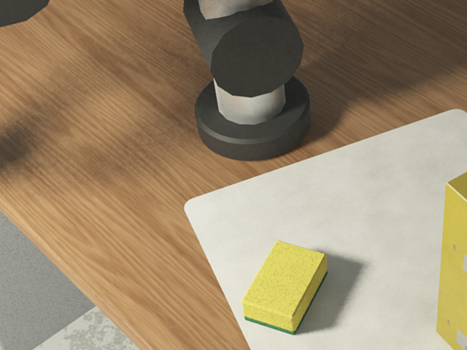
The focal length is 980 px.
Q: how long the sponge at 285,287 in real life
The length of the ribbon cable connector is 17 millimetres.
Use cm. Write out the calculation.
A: Depth ≈ 99.4 cm
Edges: (264, 325), (305, 248)
Size in the image = √((305 − 264)² + (325 − 248)²) = 87 px
Real size = depth × size in the image / focal length = 99.4 × 87 / 980 = 8.8 cm
